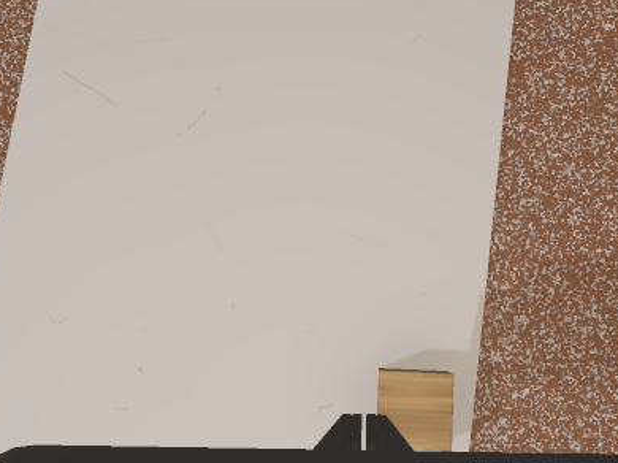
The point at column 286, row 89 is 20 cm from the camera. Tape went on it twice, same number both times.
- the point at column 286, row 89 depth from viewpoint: 20 cm
